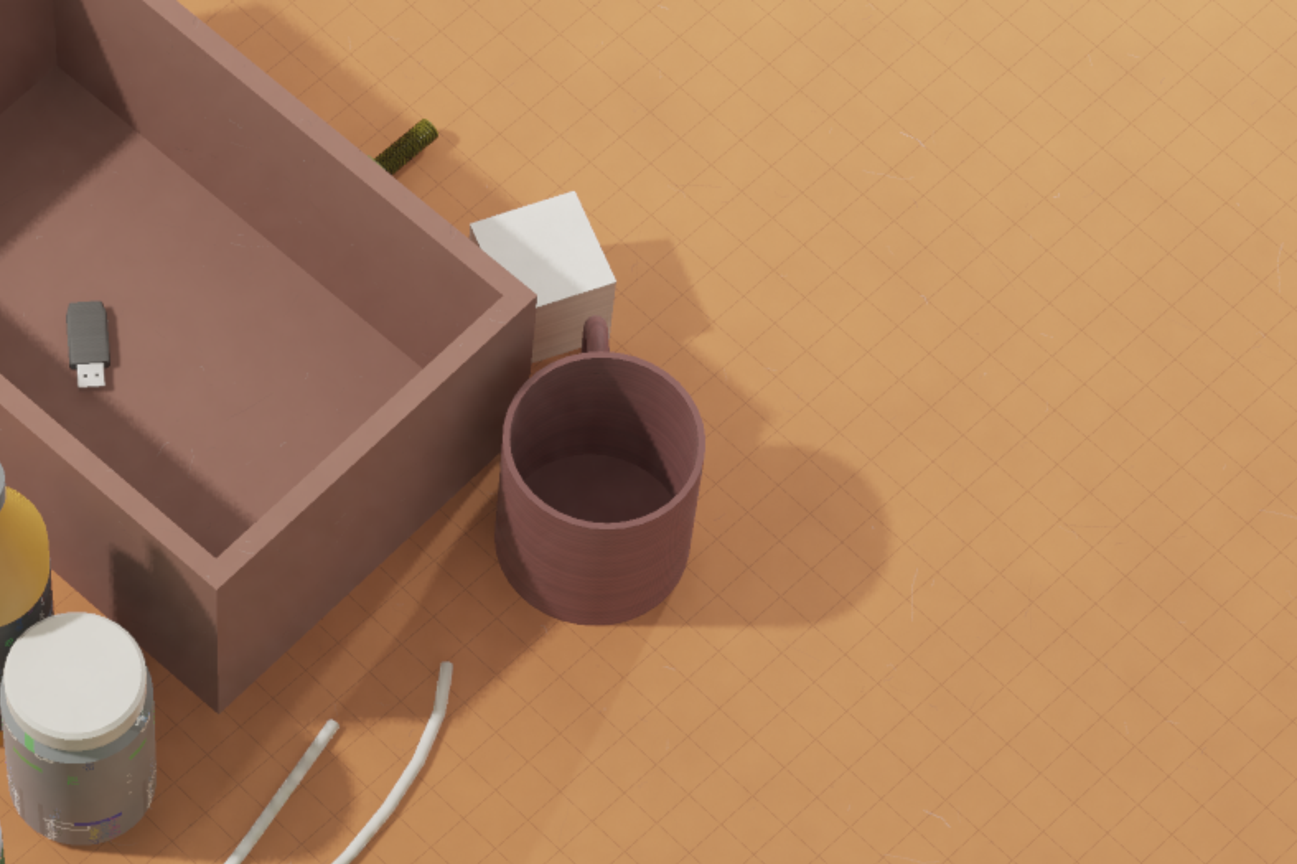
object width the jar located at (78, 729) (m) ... 0.06
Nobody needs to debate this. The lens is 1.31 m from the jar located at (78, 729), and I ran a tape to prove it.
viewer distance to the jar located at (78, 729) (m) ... 1.31
